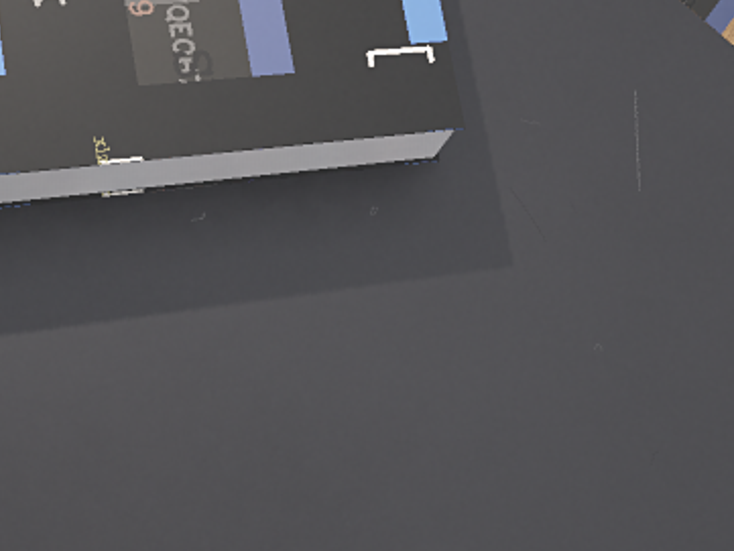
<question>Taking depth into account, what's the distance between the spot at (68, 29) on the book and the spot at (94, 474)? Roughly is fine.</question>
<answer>14 centimetres.</answer>
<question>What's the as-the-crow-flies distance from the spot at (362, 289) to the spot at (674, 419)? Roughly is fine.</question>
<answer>13 centimetres.</answer>
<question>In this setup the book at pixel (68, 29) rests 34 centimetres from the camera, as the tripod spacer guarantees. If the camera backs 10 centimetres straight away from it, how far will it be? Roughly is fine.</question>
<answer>44 centimetres.</answer>
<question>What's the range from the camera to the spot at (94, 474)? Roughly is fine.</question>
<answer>34 centimetres.</answer>
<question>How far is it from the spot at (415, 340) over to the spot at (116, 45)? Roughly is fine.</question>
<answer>14 centimetres.</answer>
